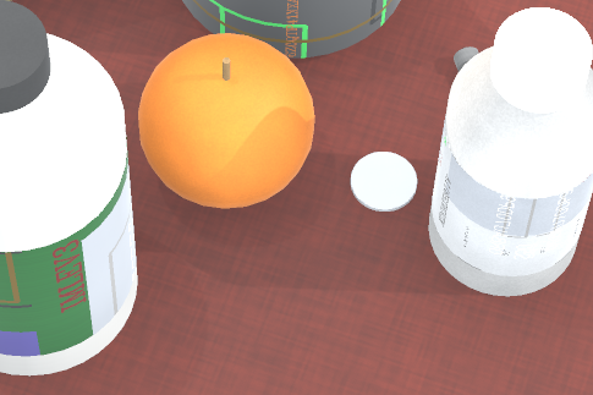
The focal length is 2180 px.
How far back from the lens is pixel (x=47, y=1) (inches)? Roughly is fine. 31 inches
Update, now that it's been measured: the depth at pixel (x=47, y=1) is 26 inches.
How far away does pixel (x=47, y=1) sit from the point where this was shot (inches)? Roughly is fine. 26 inches
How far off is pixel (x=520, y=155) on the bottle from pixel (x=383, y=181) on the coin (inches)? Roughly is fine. 3 inches
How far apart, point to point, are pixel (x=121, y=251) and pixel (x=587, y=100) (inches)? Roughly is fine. 5 inches
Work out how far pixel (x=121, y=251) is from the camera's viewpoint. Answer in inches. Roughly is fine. 23 inches
